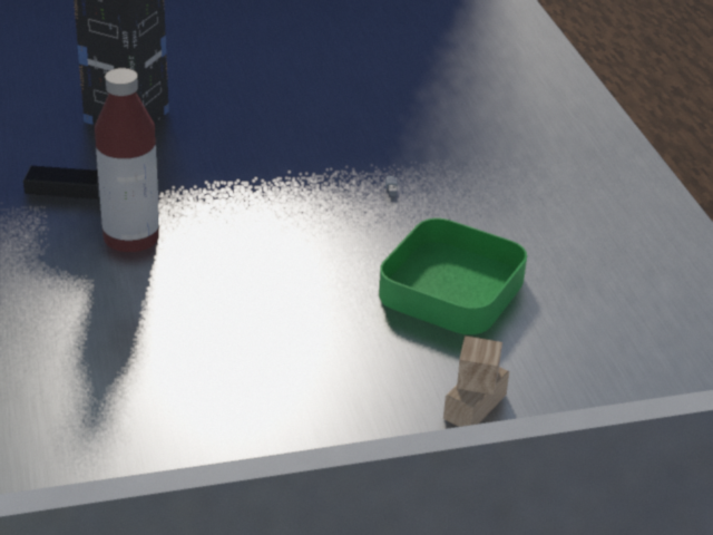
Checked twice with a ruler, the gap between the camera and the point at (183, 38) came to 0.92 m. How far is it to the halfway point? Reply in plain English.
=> It works out to 0.46 m.
